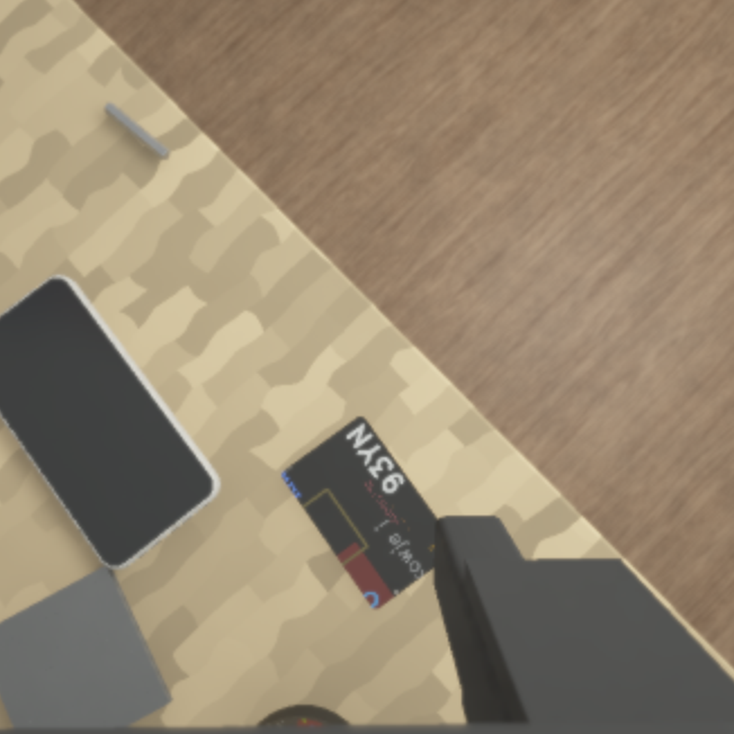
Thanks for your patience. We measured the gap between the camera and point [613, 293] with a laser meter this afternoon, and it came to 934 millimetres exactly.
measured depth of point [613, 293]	934 millimetres.
